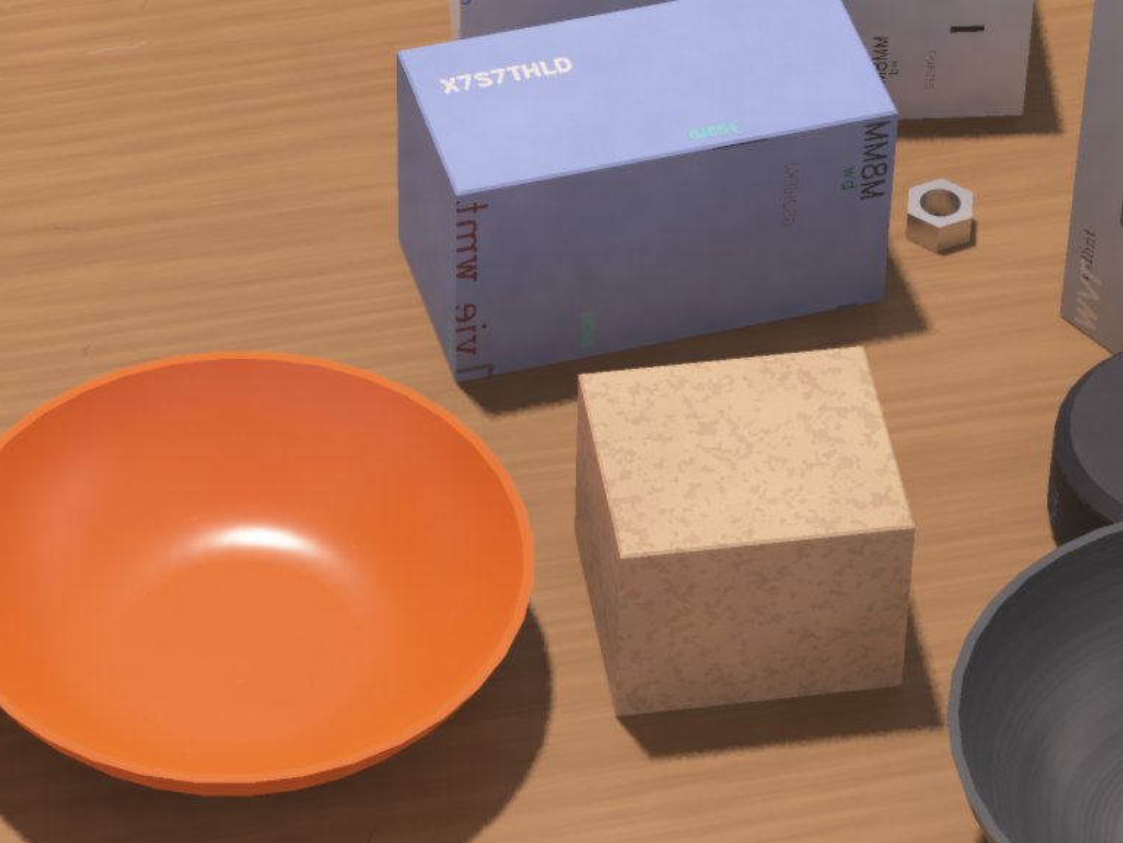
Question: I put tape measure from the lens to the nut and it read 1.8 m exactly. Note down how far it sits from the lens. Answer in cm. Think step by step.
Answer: Depth = 180.0 cm (from the question)
Answer: 180.0 cm
